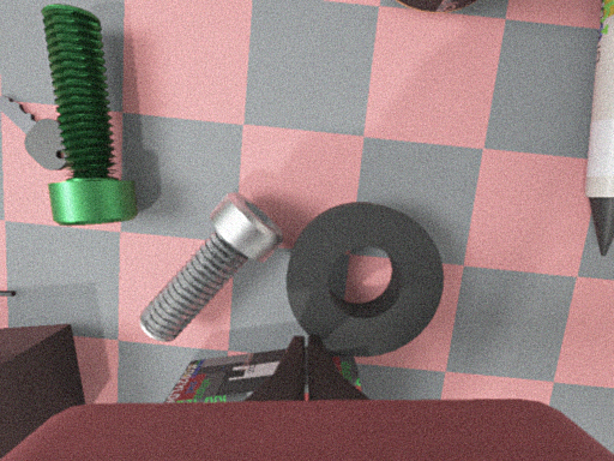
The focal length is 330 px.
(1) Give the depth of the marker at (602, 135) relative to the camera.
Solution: I'd say 14 centimeters.
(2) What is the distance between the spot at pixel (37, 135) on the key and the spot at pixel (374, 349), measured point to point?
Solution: About 17.9 centimeters, straight-line.
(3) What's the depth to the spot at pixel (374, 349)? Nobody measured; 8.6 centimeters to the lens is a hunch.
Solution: Roughly 14.6 centimeters.
